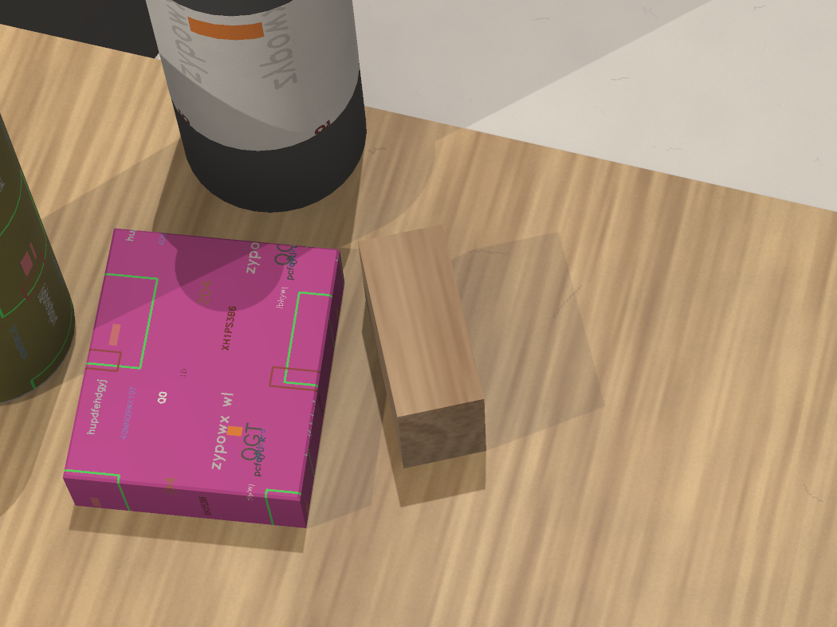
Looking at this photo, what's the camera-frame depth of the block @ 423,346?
Close to 28 in.

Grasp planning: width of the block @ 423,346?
Looks like 1 in.

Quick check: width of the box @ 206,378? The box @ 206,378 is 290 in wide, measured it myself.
I think there's been a mix-up: it looks like 3 in, not 290 in.

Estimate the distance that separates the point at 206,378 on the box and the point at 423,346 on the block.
3 in or so.

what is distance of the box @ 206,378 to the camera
Approximately 28 in.

